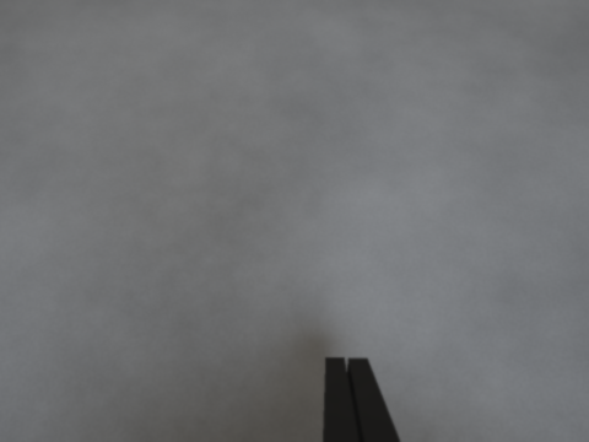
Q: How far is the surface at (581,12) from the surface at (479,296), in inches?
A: 6.6 inches
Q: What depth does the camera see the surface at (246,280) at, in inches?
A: 7 inches
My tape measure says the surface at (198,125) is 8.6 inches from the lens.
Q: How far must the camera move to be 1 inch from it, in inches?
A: 7.6 inches
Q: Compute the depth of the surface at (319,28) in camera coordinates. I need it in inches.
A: 10 inches
